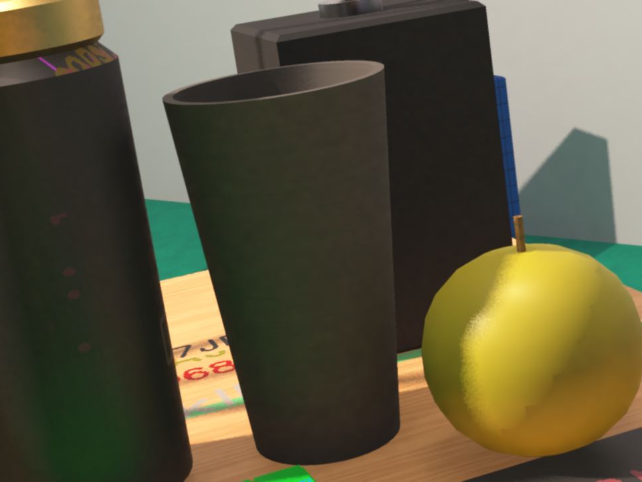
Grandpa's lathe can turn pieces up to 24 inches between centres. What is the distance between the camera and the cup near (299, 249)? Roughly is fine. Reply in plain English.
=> The scene depth at the cup near (299, 249) is 15 inches.
